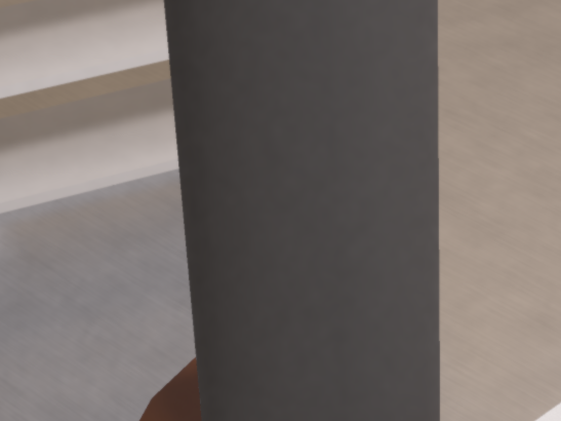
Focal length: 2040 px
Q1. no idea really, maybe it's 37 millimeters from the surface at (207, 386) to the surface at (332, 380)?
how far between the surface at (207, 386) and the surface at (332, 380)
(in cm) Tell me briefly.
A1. Somewhere around 3.8 cm.

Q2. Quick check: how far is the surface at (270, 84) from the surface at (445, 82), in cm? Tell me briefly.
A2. Estimated: 201.9 cm.

